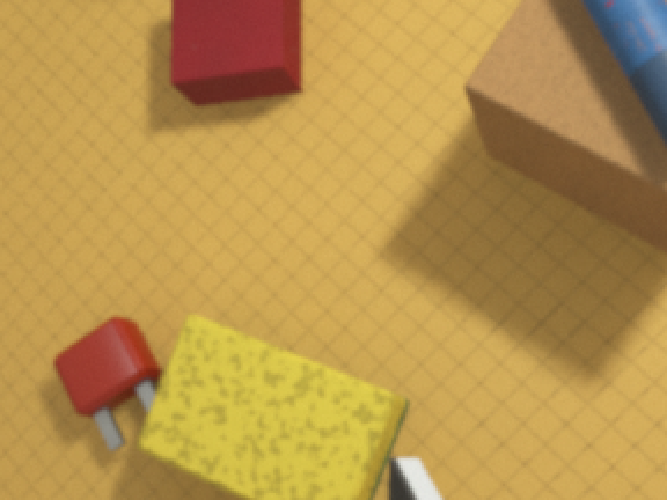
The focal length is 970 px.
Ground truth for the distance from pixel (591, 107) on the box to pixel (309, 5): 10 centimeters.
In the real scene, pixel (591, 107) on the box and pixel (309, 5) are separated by 10 centimeters, point to point.
